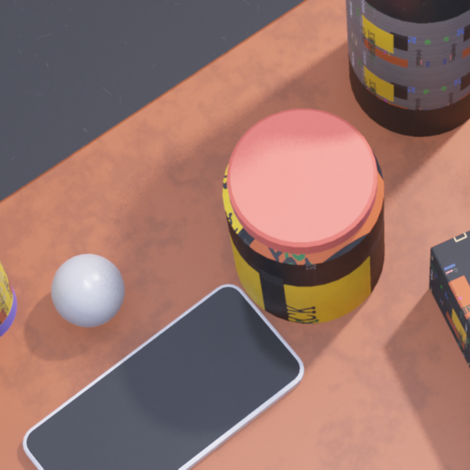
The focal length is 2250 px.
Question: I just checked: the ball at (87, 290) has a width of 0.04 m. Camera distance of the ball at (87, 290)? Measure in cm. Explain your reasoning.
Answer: Real size ~ 4.0 cm (from the question)
Edges: (51, 290), (124, 290)
Size in the image = 124 - 51 = 73 px
Depth = focal length * real size / size in the image = 2250 * 4.0 / 73 = 123.3 cm
